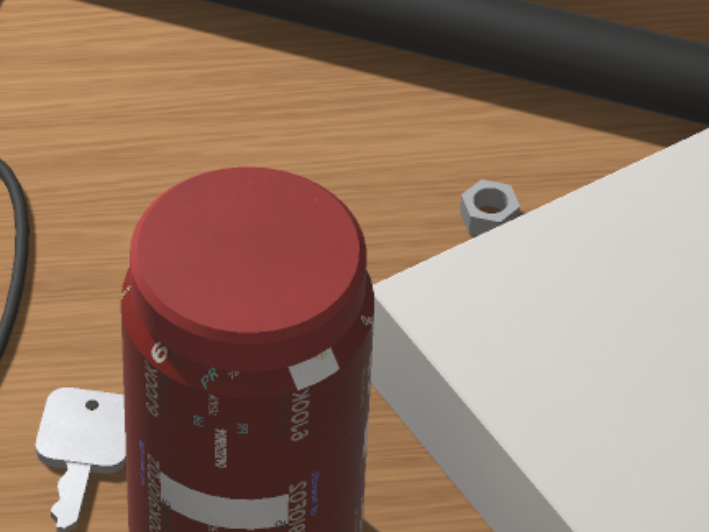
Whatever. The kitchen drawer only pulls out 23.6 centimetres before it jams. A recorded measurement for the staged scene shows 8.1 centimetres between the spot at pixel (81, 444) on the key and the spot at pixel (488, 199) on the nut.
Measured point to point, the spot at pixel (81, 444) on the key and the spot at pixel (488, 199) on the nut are 8.1 centimetres apart.
